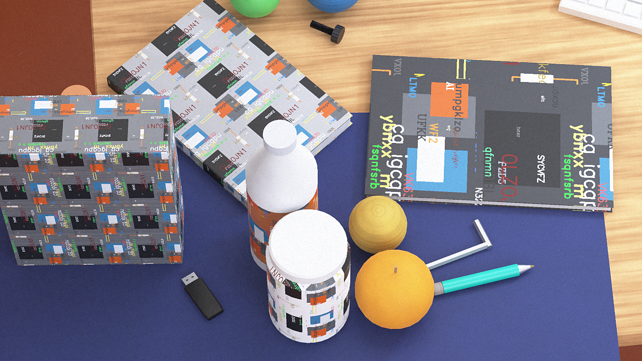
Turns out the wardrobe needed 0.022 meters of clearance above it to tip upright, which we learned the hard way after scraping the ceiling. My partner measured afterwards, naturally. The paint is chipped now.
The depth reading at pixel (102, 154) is 1.7 meters.
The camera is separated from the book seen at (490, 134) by 1.94 meters.
